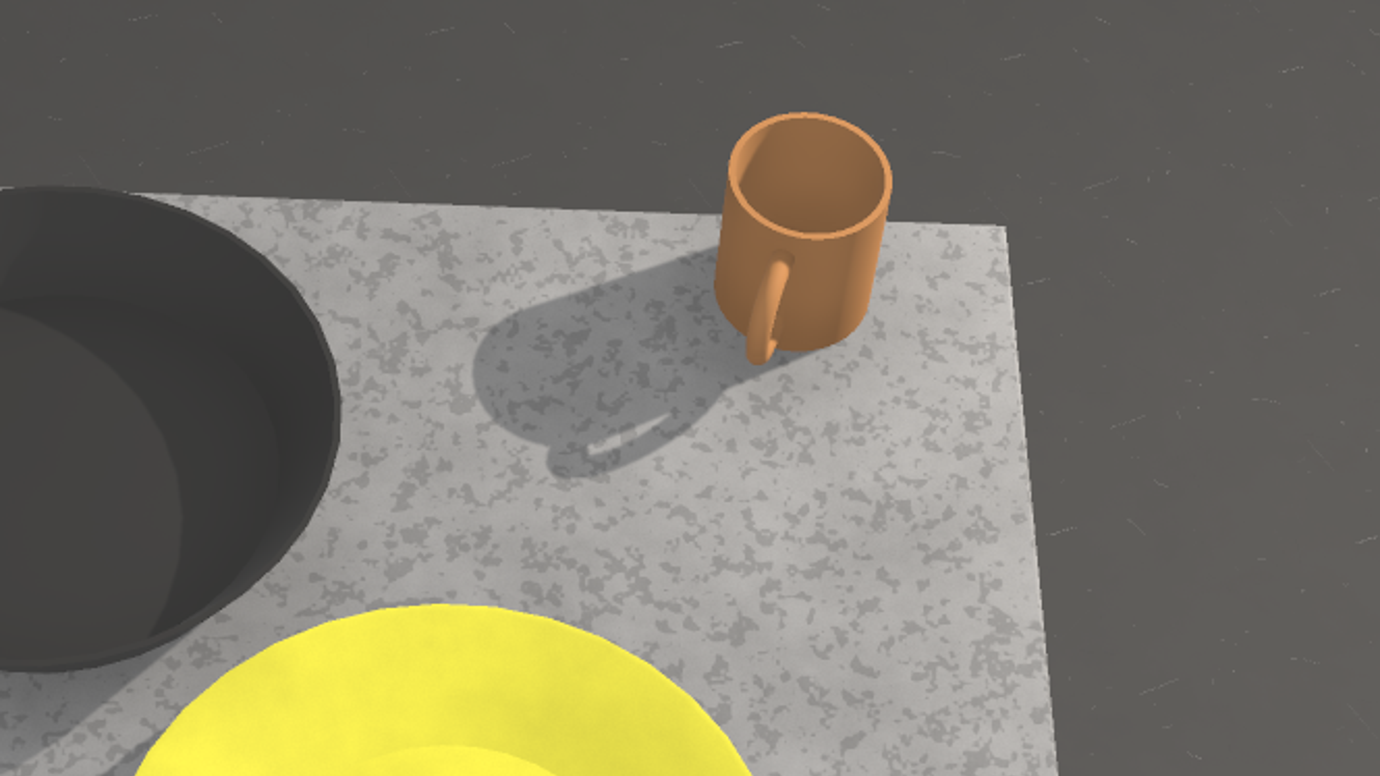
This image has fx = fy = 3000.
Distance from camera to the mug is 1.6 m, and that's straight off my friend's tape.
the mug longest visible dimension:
0.13 m.
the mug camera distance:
1.6 m.
